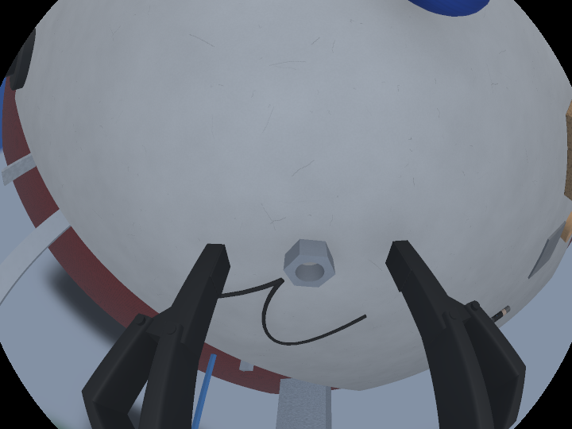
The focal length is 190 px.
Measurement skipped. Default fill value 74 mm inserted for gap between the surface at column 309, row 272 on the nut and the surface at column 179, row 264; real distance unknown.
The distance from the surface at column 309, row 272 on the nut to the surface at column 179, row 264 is 99 mm.
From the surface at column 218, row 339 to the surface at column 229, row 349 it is 37 mm.
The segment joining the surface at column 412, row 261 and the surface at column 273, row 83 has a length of 103 mm.
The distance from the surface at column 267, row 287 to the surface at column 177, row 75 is 139 mm.
